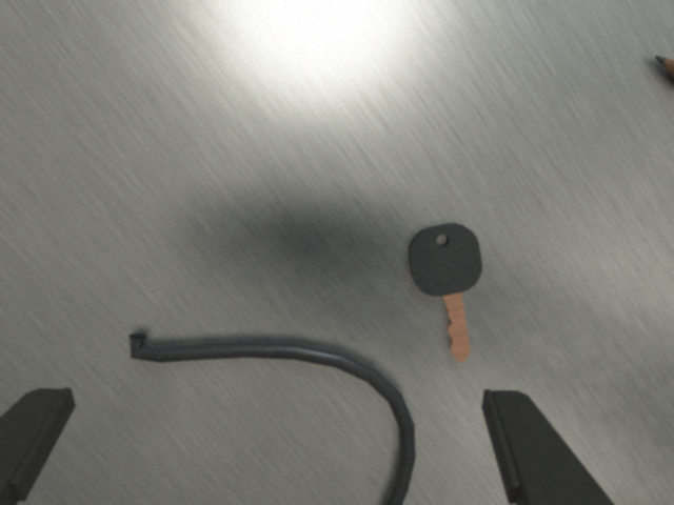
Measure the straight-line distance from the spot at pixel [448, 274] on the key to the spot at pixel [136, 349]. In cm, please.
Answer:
Around 10.4 cm.
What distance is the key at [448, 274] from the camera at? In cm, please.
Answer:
It's roughly 19.9 cm from the lens.
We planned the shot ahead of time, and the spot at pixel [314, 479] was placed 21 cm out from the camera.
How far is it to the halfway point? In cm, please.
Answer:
That would be 10.5 cm.
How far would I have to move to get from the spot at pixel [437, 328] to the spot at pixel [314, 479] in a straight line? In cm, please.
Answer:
I get 6.7 cm.
